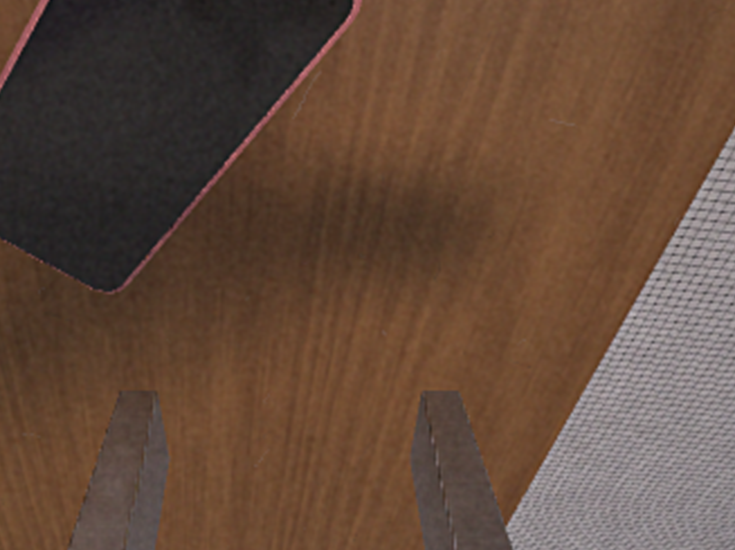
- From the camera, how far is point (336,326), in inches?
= 10.3
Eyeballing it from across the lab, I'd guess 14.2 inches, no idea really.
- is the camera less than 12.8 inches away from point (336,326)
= Yes
